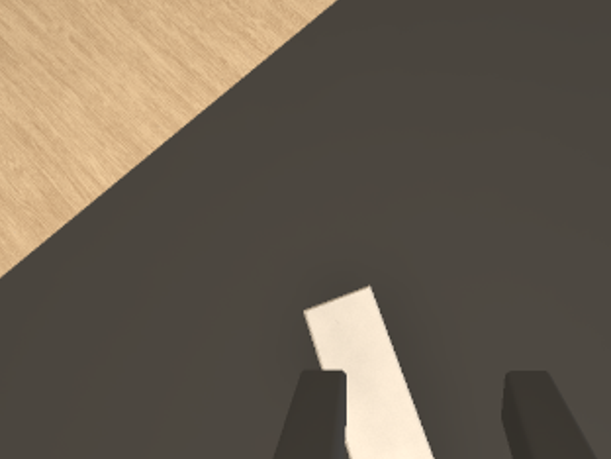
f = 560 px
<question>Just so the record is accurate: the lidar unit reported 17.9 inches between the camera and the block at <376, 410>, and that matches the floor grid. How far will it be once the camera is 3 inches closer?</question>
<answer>14.9 inches</answer>
